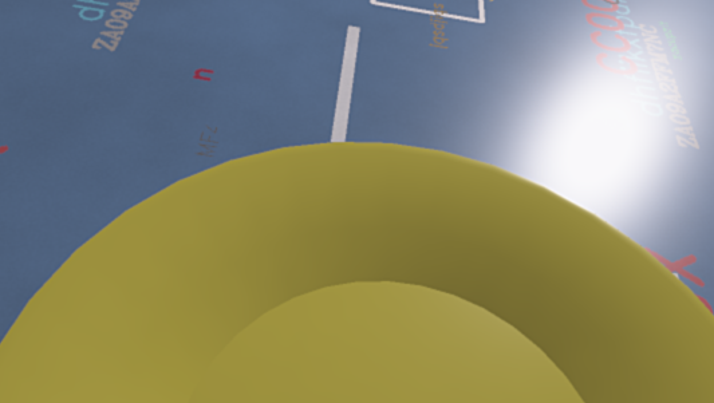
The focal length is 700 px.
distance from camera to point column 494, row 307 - 179 mm
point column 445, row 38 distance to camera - 260 mm
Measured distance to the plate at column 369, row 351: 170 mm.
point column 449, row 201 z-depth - 193 mm
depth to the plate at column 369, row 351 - 170 mm
